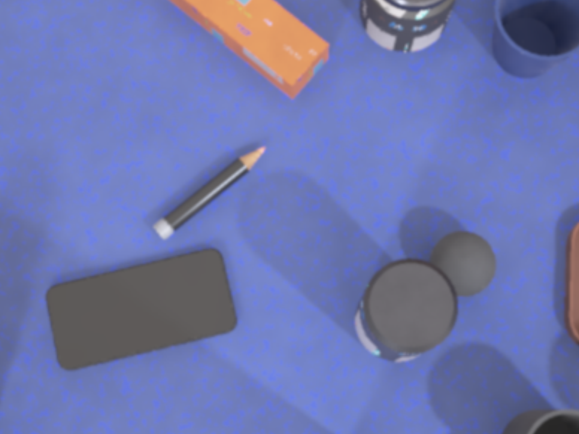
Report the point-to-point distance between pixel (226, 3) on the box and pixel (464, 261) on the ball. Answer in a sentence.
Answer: It's about 28.6 cm.
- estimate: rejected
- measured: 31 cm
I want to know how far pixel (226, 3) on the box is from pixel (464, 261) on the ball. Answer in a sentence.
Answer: It comes to 31 cm.
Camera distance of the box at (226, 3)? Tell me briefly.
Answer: 88.5 cm from the camera.
